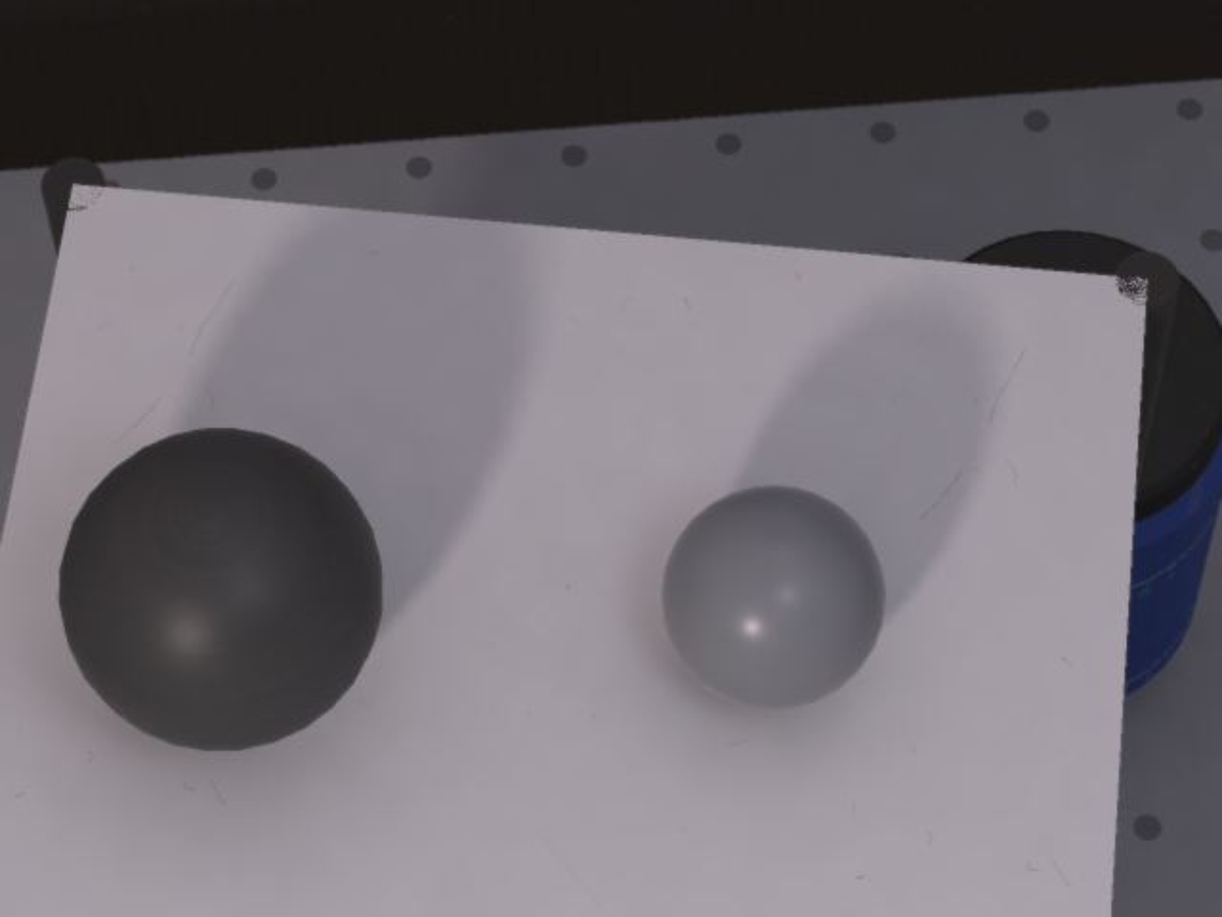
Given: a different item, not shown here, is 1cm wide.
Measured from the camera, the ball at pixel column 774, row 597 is 74cm away.
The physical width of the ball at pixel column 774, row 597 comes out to 4cm.
